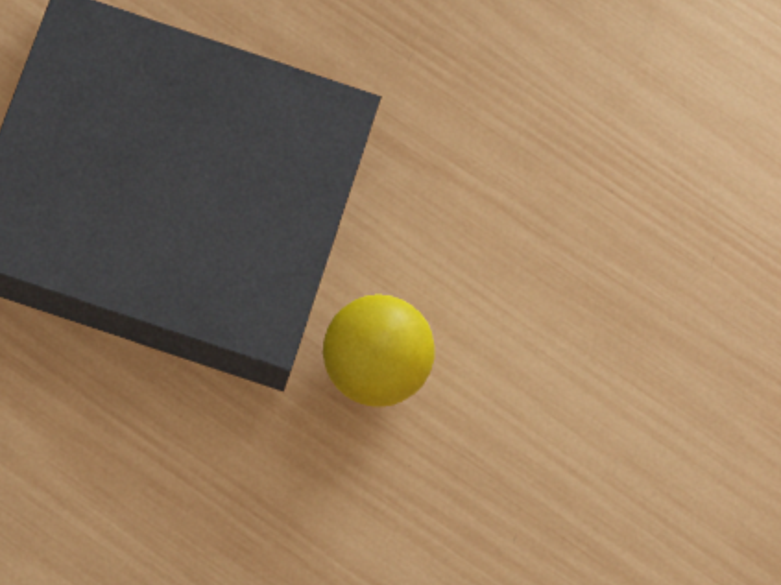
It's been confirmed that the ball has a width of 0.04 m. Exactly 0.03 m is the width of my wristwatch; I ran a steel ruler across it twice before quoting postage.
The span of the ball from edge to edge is 0.04 m.
